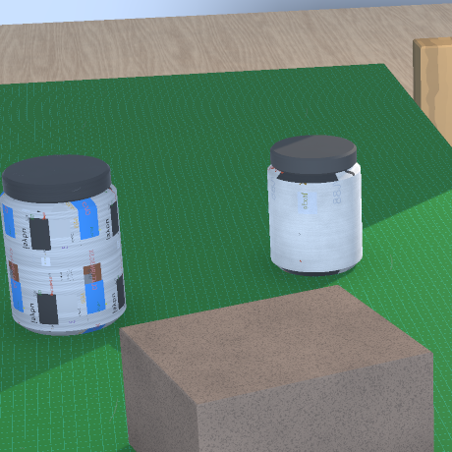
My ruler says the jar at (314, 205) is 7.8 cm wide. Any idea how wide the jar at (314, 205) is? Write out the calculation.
Actual size = 7.8 cm (from the question)
There's nothing to calculate: the width is 7.8 cm.
